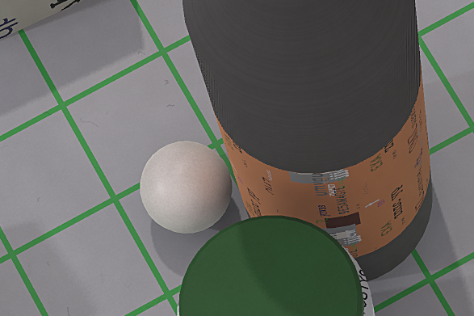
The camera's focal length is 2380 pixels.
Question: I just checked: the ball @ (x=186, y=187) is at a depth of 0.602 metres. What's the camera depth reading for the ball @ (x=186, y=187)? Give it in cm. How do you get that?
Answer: Depth = 60.2 cm (your figure)
Answer: 60.2 cm
